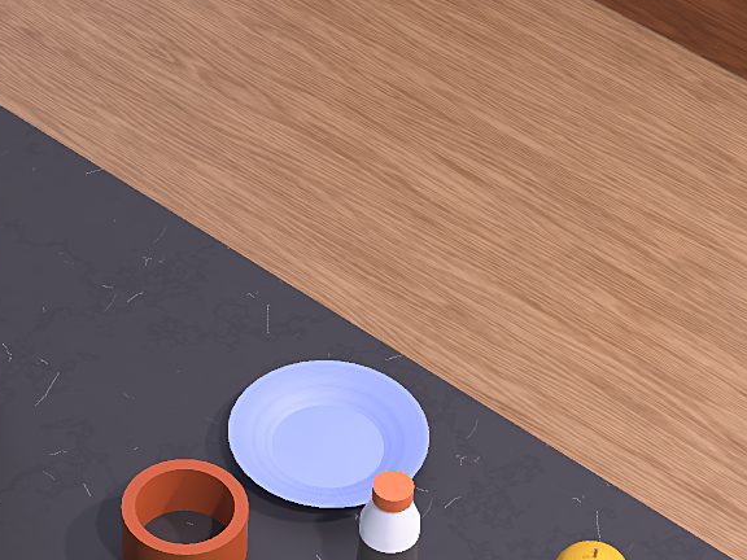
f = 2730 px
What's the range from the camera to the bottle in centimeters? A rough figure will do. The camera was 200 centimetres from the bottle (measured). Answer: 200 centimetres
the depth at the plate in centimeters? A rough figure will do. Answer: approximately 218 centimetres
